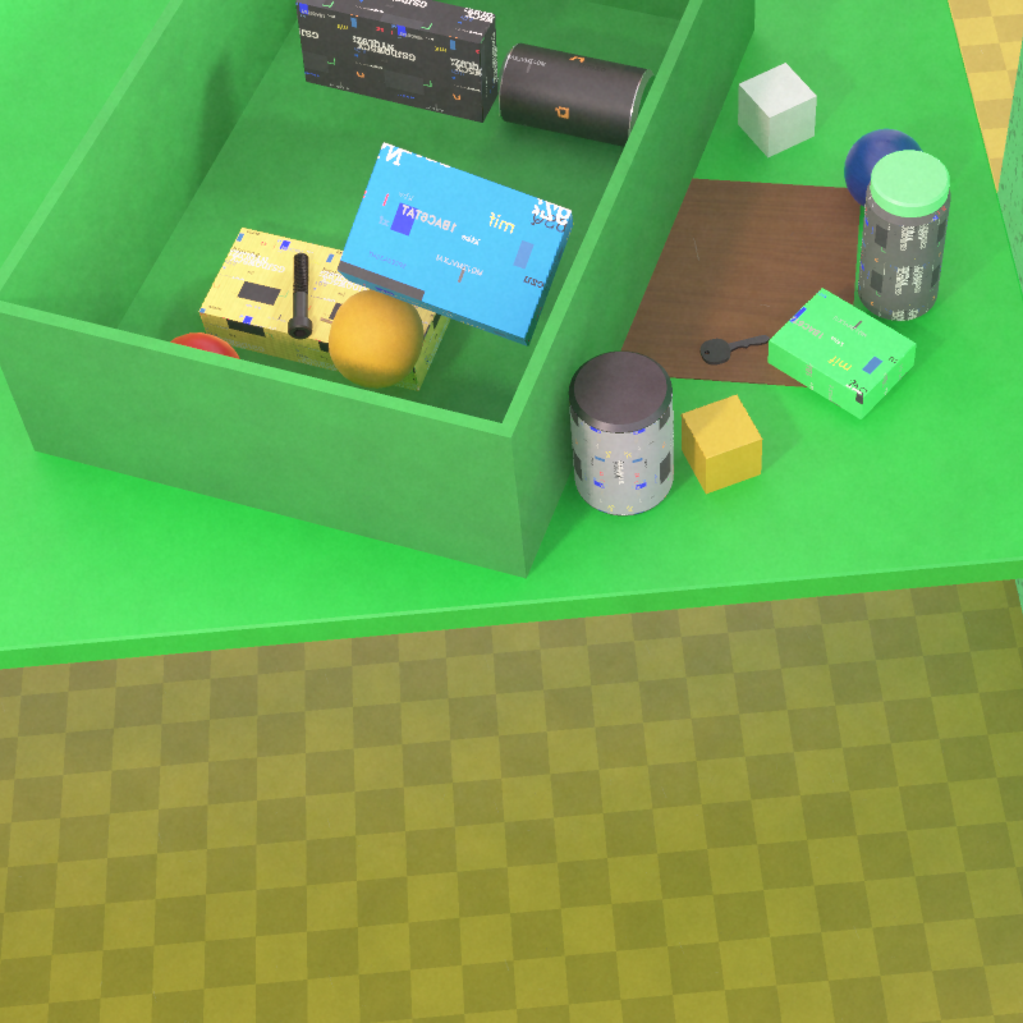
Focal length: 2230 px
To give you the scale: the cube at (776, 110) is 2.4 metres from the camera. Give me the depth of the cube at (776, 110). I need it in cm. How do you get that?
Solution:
Depth = 240.0 cm (your figure)
No estimate is needed, so the answer is 240.0 cm.
